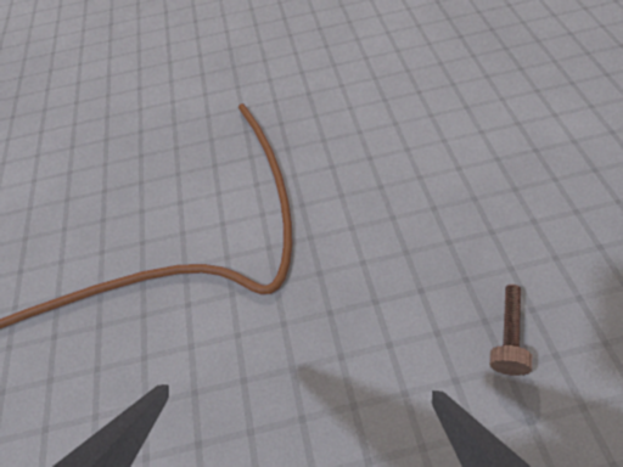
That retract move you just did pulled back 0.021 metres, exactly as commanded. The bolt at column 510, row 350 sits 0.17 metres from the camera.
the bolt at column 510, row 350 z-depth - 0.17 metres
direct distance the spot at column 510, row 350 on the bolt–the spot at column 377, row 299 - 0.053 metres
